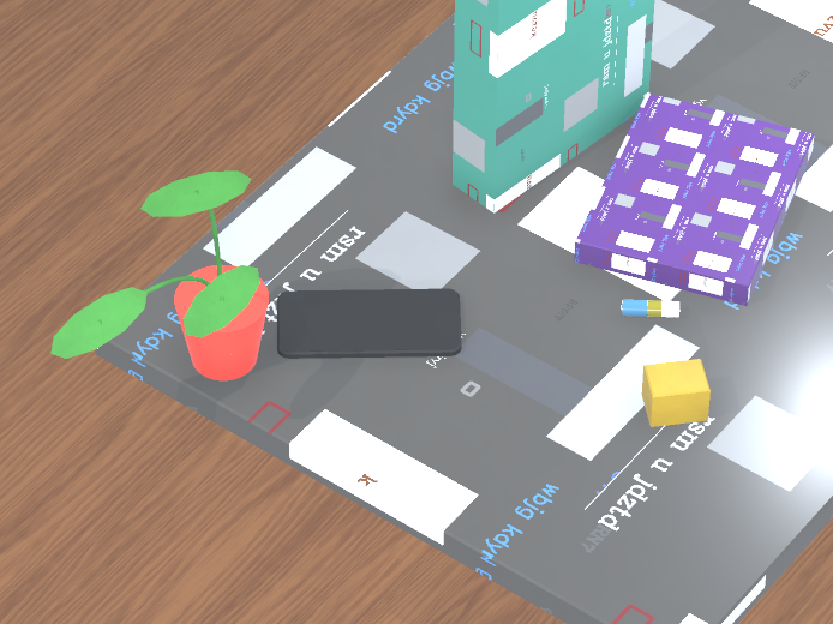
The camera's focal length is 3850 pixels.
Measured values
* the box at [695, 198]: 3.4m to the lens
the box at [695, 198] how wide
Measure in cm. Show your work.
Distance: about 340.0 cm (given)
Opposite edges: (606, 175), (783, 220)
Span in the image = sqrt((783 - 606)^2 + (220 - 175)^2) = 183 px
Physical span = distance * span in the image / focal length = 340.0 * 183 / 3850 = 16.2 cm
